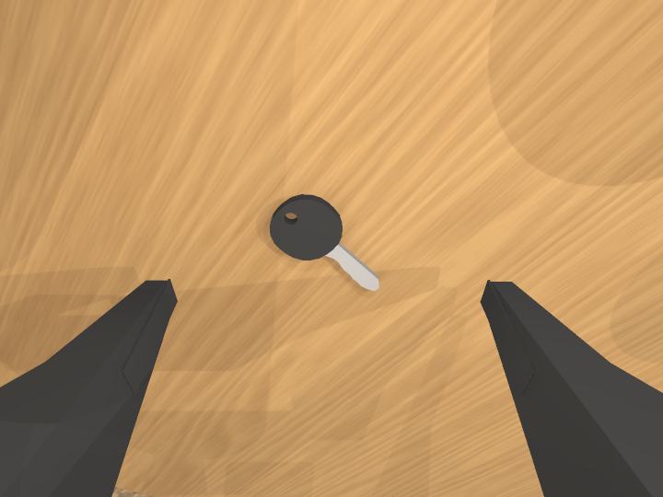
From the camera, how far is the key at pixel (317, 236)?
Close to 0.115 m.
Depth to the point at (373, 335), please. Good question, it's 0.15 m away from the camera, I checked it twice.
The depth is 0.15 m.
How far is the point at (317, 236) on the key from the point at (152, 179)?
Straight line: 0.051 m.
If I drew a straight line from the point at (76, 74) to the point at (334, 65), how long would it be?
Straight line: 0.063 m.
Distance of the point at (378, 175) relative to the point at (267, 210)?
I get 0.035 m.
